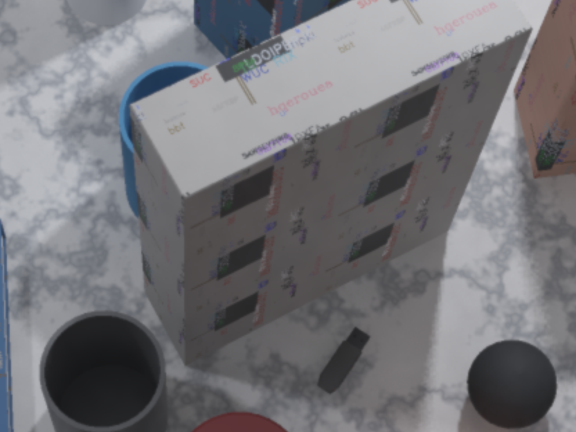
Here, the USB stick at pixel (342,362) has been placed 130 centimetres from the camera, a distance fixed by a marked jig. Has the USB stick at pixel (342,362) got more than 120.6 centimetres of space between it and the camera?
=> yes
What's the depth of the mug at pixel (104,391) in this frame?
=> 128.4 centimetres
